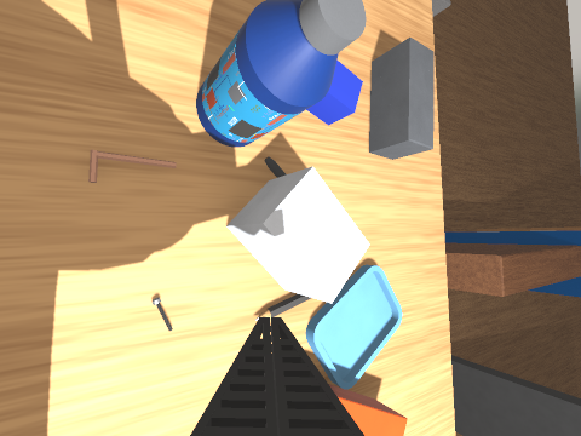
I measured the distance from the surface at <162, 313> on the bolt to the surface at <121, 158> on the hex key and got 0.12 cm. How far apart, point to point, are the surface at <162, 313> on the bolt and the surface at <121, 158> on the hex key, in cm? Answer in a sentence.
About 11 cm, going by the photo. Is 0.12 cm a typo?
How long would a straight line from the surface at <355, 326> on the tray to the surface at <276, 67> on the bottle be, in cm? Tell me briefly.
Roughly 25 cm.
